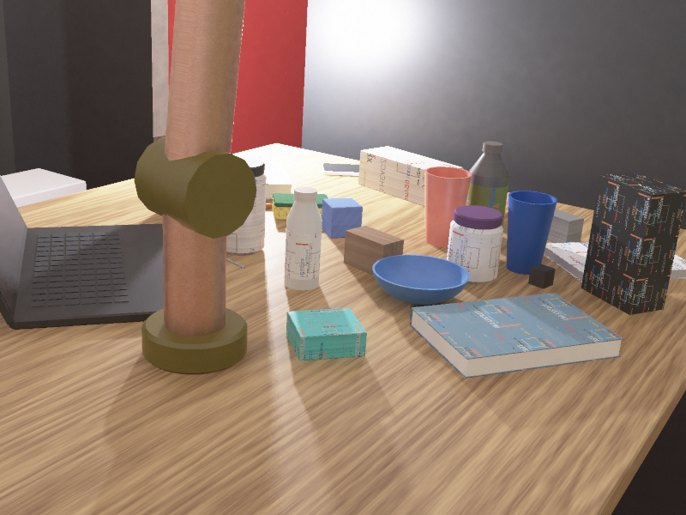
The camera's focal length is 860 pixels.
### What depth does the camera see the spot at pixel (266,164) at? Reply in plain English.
The depth of the spot at pixel (266,164) is 163.1 centimeters.

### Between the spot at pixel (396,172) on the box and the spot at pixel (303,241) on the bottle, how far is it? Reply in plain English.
The spot at pixel (303,241) on the bottle and the spot at pixel (396,172) on the box are 49.8 centimeters apart.

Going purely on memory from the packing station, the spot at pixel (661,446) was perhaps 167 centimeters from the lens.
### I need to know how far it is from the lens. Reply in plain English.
Relative to the camera, the spot at pixel (661,446) sits at a depth of 173.2 centimeters.

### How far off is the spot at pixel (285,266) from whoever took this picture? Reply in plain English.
Measured from the camera, the spot at pixel (285,266) is 112.6 centimeters away.

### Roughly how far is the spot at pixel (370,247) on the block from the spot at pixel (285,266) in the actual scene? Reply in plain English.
Measured in 3D, the distance from the spot at pixel (370,247) on the block to the spot at pixel (285,266) is 12.8 centimeters.

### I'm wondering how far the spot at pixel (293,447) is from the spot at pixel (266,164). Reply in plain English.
The segment joining the spot at pixel (266,164) and the spot at pixel (293,447) has a length of 93.1 centimeters.

